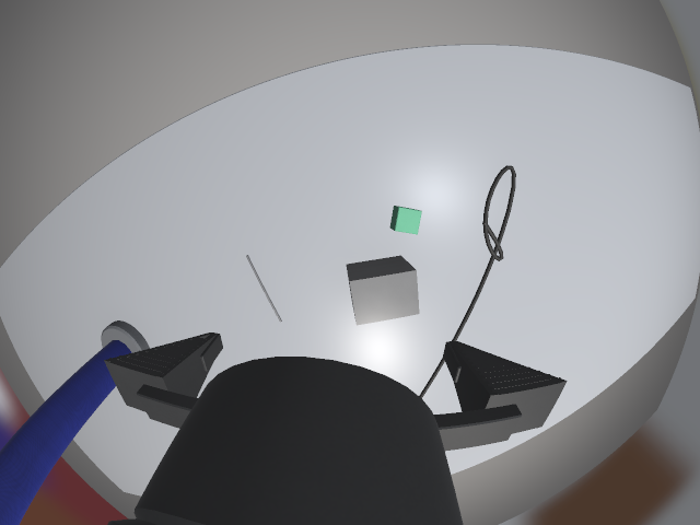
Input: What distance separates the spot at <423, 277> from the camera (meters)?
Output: Approximately 0.304 m.
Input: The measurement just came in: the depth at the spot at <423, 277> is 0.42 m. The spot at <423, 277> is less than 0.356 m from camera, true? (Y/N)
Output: N.
